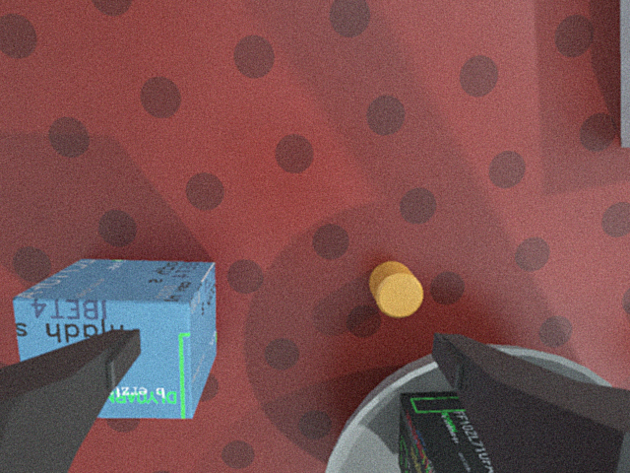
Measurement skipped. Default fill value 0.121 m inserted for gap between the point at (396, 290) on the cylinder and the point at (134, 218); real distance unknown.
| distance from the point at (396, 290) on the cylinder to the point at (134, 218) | 0.143 m |
